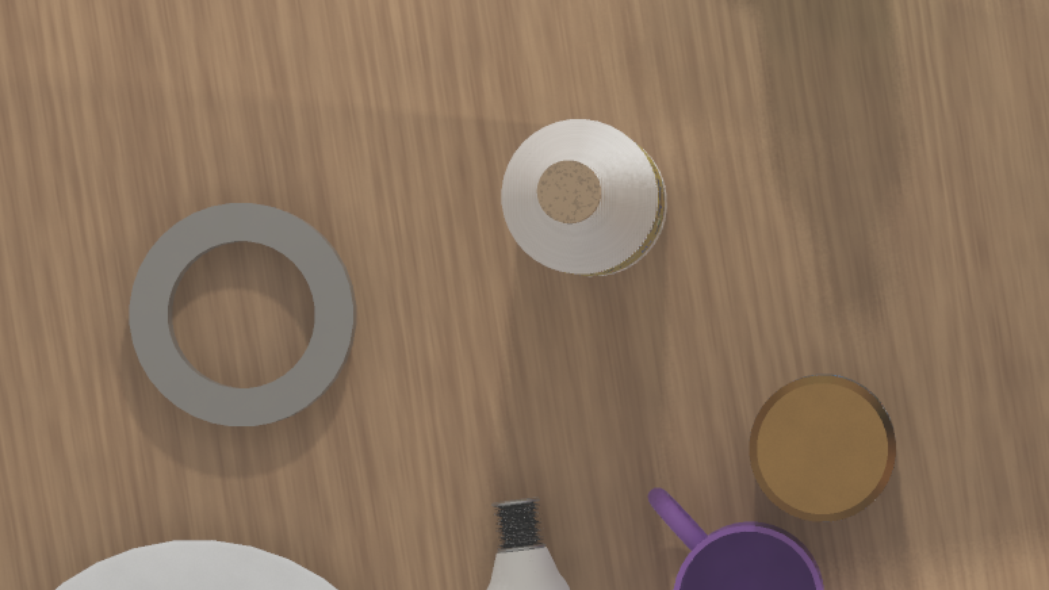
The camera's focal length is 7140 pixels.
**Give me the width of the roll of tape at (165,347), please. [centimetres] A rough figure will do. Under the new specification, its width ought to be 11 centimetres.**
About 12 centimetres

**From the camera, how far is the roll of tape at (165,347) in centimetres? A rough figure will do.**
About 367 centimetres

